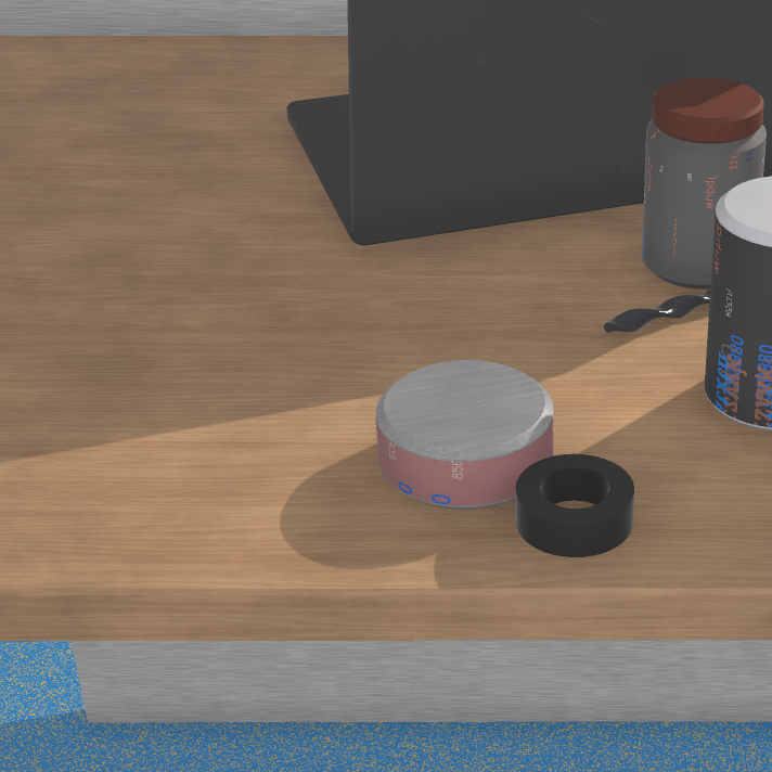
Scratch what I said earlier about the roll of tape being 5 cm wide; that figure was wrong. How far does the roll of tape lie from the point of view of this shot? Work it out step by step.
Physical span ≈ 5.3 cm
Edges: (516, 505), (633, 505)
Apparent span = 633 − 516 = 117 px
Focal length ≈ 1660 px
Distance = focal length × physical span ÷ apparent span = 1660 × 5.3 ÷ 117 = 75.2 cm
